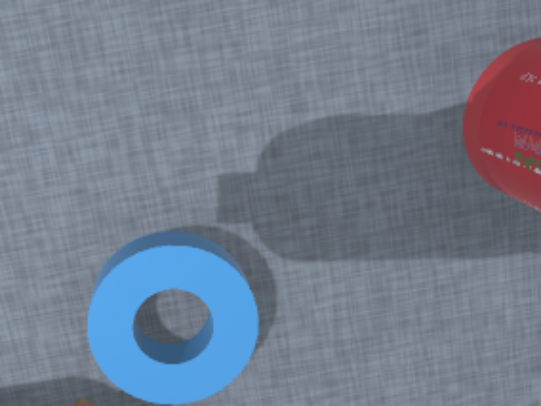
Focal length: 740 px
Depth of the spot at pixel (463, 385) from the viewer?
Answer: Estimated at 33.9 cm.
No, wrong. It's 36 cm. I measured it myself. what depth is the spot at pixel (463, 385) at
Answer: Depth: 36 cm.
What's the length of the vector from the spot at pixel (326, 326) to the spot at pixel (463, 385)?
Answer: I get 7.3 cm.
